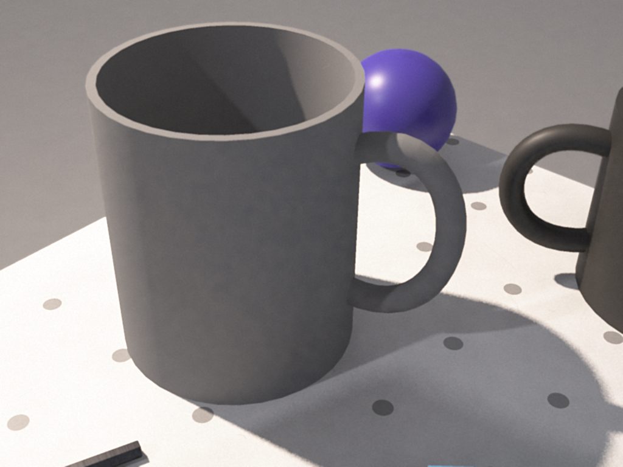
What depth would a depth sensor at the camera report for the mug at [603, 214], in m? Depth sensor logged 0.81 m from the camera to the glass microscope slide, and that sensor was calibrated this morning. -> 0.315
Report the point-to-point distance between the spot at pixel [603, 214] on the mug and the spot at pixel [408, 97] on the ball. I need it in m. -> 0.106
